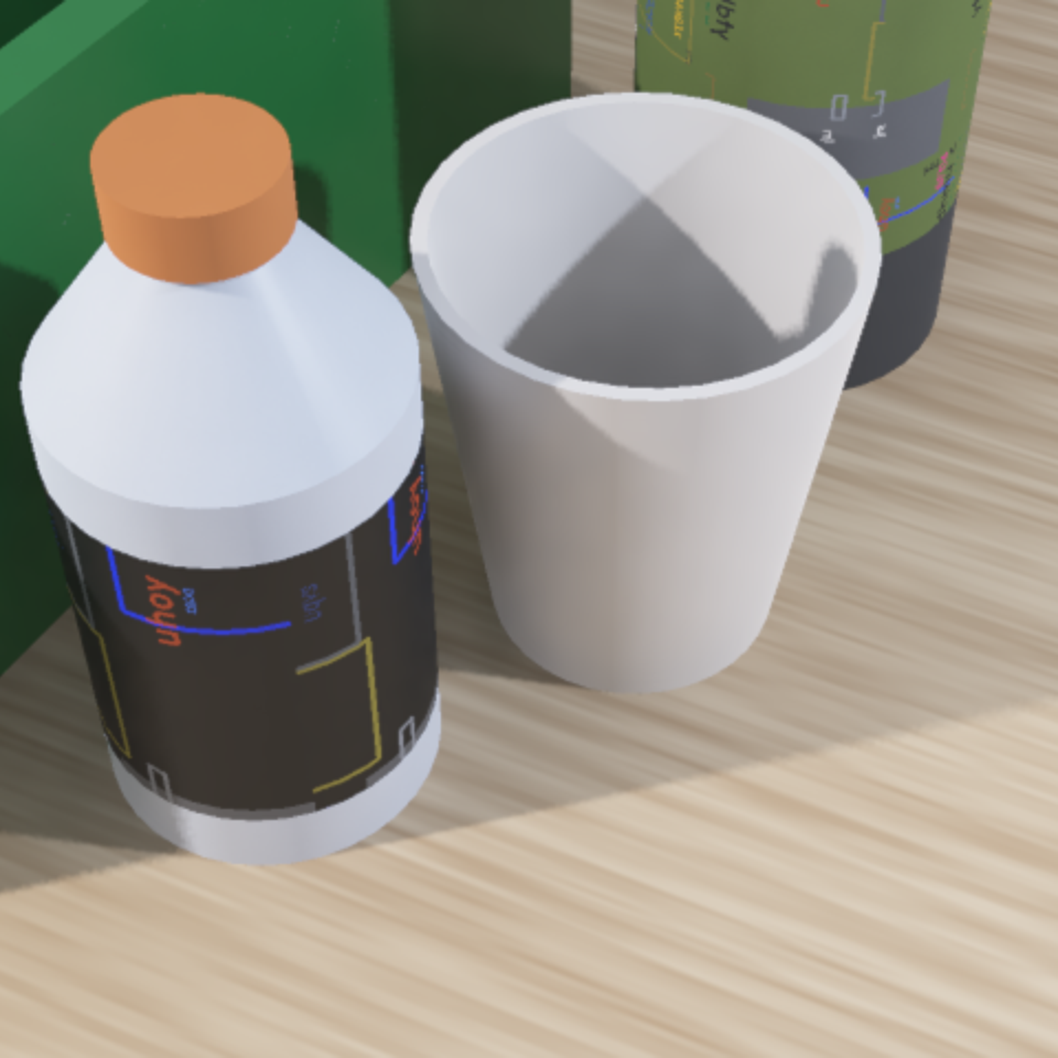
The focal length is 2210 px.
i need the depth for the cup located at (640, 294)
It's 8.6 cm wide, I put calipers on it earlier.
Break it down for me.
True size ≈ 8.6 cm (from the question)
Opposite edges: (455, 433), (858, 337)
Size in the image = √((858 − 455)² + (433 − 337)²) = 414 px
Depth = focal length × true size ÷ size in the image = 2210 × 8.6 ÷ 414 = 45.9 cm
